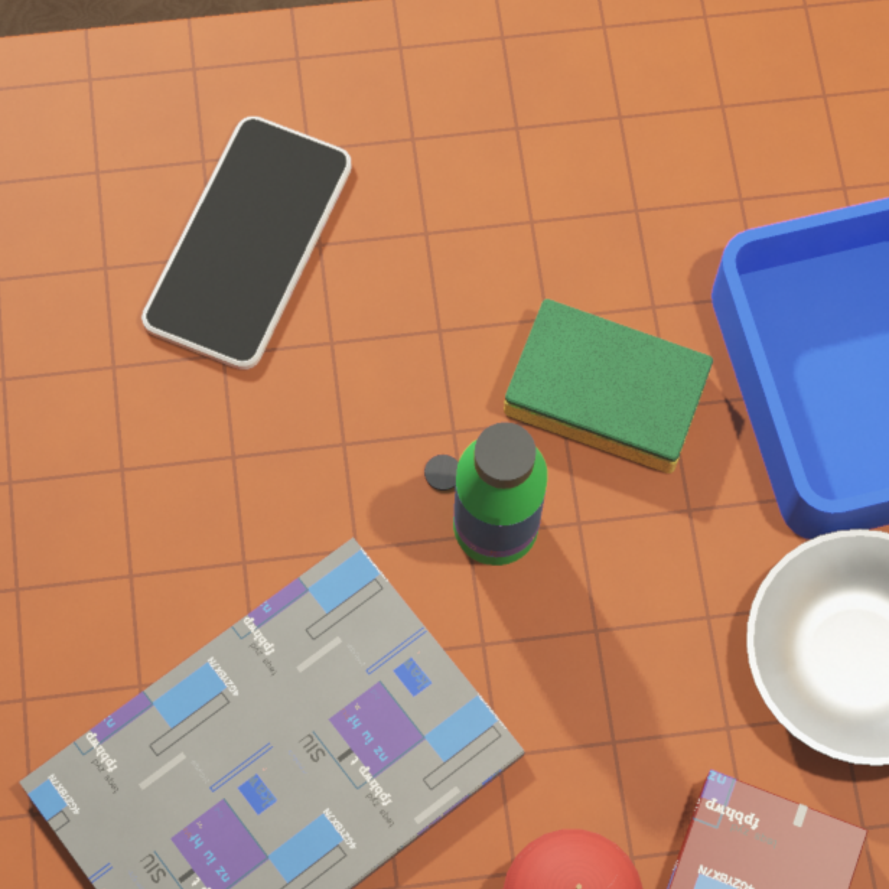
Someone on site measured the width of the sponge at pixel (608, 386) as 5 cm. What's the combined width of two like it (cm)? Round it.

10 cm

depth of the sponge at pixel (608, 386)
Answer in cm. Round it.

91 cm

